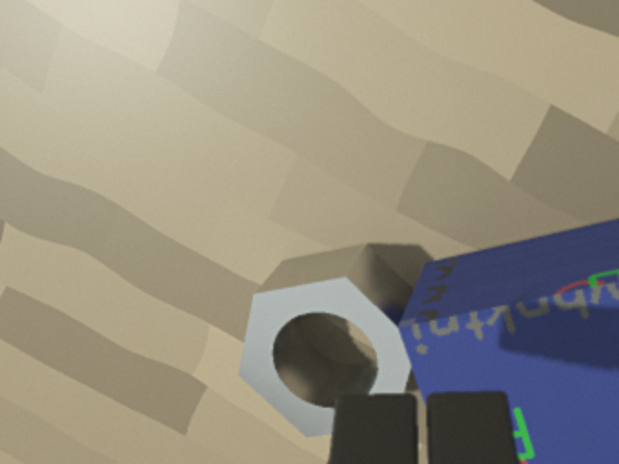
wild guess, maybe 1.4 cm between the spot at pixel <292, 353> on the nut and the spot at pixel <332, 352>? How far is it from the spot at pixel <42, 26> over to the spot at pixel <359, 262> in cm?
7.7
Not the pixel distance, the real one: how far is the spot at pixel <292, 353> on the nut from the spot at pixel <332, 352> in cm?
1.1
